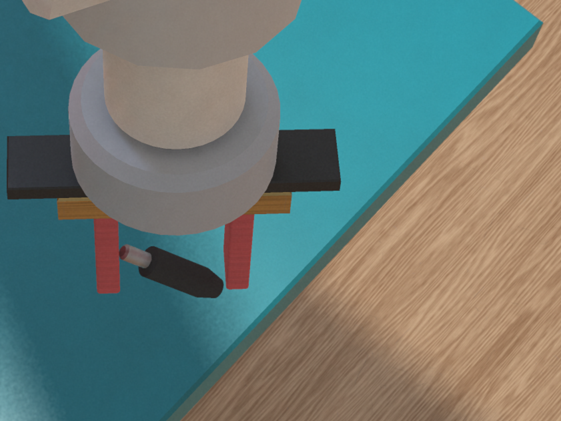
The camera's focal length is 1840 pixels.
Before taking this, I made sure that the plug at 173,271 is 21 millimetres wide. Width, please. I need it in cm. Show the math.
Real size = 2.1 cm (as stated)
No estimate is needed, so the answer is 2.1 cm.
